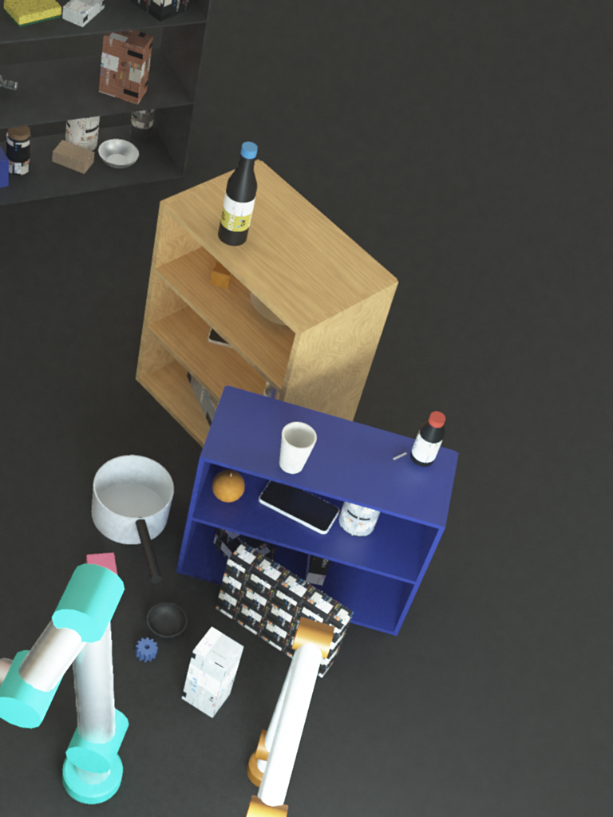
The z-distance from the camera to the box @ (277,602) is 2.72 m.
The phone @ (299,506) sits 2.8 m from the camera.
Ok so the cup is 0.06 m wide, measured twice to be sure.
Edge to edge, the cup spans 0.06 m.
